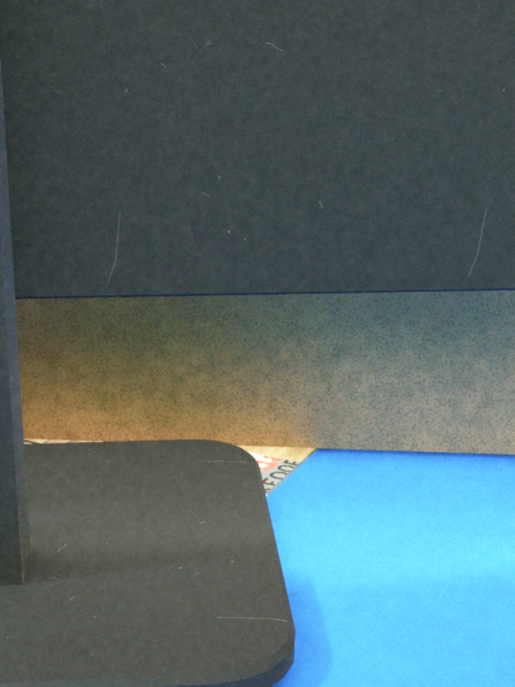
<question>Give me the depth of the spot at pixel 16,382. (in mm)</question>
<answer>The camera is 359 mm from the spot at pixel 16,382.</answer>
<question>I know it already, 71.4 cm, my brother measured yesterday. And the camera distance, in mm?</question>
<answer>Using the given value, 714 mm.</answer>
